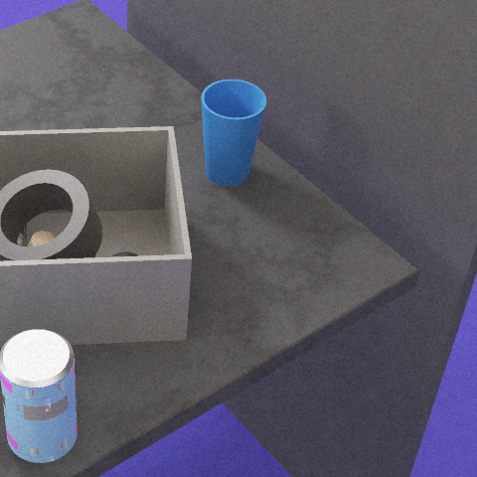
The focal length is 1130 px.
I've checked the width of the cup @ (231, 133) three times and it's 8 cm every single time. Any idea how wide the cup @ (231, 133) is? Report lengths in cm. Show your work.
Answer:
True span = 8.0 cm, as given
Answer: 8.0 cm
